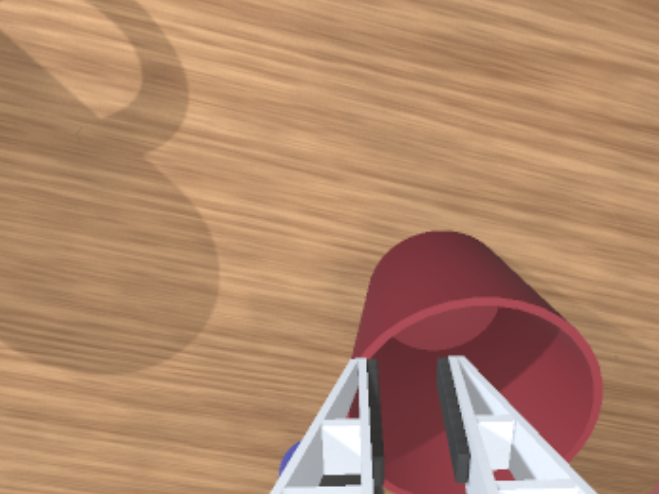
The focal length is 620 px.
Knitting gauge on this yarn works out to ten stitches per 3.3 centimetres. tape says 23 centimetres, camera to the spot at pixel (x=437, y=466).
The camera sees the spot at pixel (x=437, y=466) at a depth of 23 centimetres.
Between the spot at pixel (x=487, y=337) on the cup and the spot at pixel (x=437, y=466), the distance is 6.3 centimetres.
